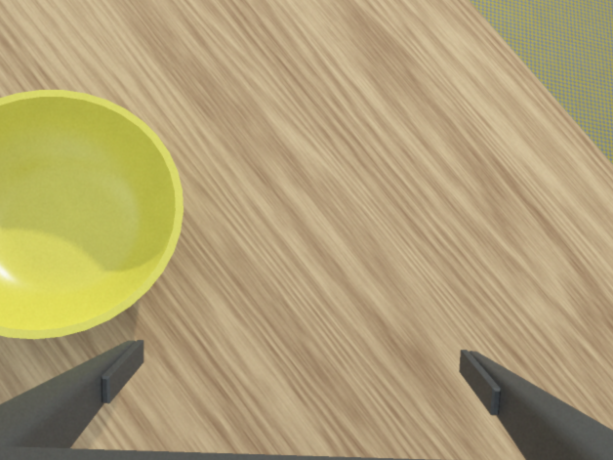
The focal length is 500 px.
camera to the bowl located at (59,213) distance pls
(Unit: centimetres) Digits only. 21.4
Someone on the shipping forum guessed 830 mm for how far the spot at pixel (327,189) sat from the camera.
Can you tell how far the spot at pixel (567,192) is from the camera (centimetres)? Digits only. 27.3
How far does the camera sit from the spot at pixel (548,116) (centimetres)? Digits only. 28.4
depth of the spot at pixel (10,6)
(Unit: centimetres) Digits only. 23.8
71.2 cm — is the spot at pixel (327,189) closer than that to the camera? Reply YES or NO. YES
